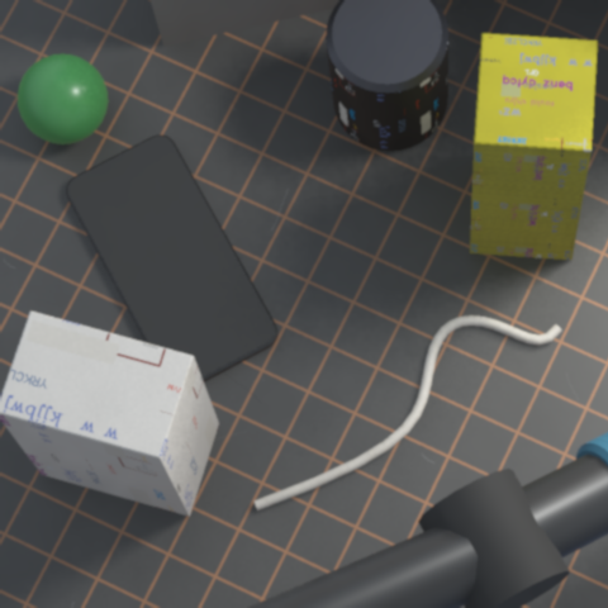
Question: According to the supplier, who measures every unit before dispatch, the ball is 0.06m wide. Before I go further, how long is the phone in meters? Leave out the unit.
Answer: 0.17

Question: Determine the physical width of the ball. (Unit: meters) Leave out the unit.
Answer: 0.06

